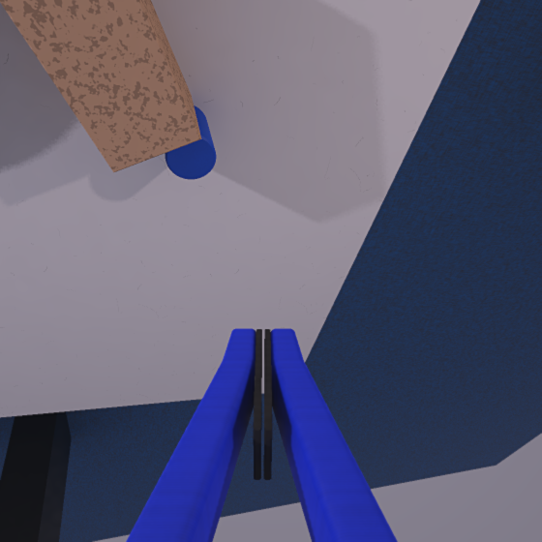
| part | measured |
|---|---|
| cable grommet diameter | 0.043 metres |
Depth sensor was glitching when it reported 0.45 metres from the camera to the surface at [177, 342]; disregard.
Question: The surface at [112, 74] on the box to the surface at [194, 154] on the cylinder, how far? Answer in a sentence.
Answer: The segment joining the surface at [112, 74] on the box and the surface at [194, 154] on the cylinder has a length of 0.066 metres.

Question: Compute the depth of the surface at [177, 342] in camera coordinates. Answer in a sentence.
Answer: The surface at [177, 342] is at a depth of 0.443 metres.

